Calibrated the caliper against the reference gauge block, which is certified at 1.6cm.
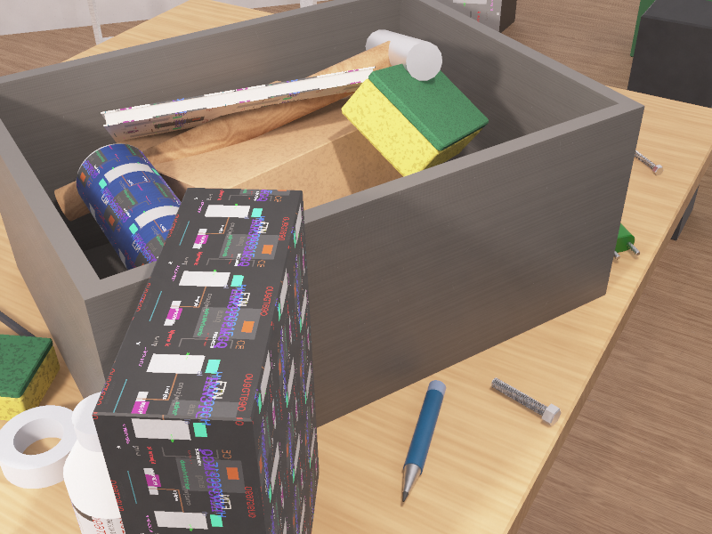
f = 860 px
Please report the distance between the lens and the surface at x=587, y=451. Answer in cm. 160.5 centimeters.
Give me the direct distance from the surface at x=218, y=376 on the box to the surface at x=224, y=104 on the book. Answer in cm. 29.4 centimeters.
